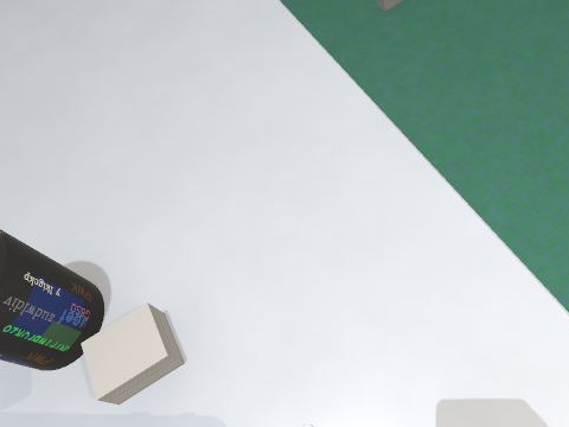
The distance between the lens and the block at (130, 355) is 25.6 centimetres.
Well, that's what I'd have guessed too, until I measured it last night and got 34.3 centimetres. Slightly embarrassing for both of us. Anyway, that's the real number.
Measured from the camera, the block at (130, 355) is 34.3 centimetres away.
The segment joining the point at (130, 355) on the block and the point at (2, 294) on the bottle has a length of 9.6 centimetres.
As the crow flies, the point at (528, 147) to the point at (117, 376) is 173.3 centimetres.
